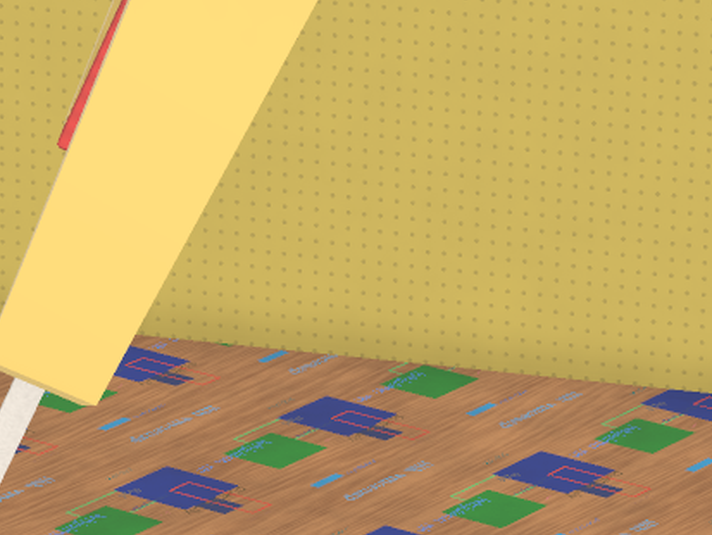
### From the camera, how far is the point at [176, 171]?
53.1 cm

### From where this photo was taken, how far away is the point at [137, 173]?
53.2 cm

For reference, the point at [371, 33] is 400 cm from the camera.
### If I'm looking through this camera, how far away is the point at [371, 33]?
400 cm

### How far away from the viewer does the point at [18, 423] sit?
57.1 cm

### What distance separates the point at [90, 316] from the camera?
54.8 cm

